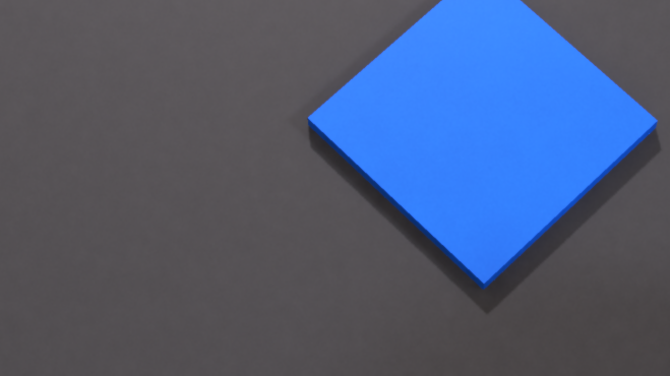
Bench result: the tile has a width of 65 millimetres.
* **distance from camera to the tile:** 564 millimetres
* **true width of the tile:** 65 millimetres
